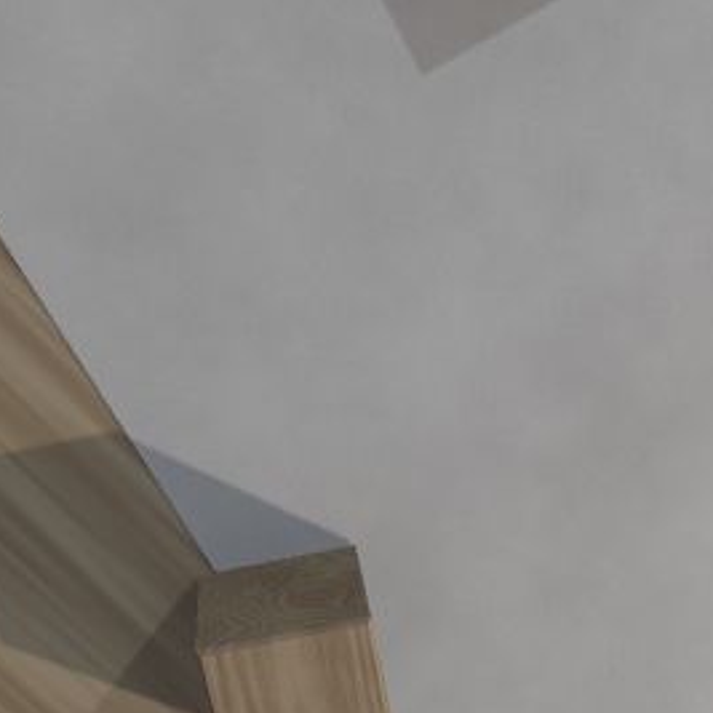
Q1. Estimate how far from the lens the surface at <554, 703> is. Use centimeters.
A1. ~29.6 cm.

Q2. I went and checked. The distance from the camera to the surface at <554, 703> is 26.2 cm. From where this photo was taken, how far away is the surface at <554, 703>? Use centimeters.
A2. 26.2 cm.

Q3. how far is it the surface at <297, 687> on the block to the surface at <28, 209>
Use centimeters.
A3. ~10.4 cm.

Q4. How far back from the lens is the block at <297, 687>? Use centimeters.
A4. ~21.9 cm.

